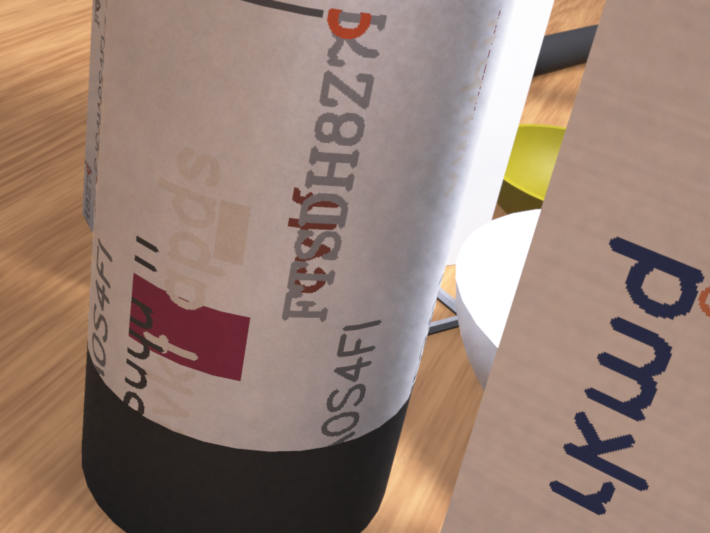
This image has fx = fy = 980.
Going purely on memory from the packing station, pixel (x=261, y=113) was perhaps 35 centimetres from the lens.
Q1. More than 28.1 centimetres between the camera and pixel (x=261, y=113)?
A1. No.

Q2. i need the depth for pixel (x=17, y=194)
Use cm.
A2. Maybe 38.9 centimetres.

